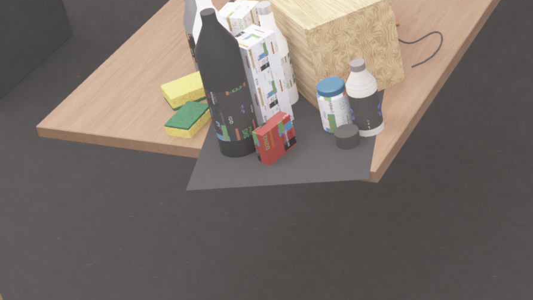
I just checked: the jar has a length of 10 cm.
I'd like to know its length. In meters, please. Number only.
0.1
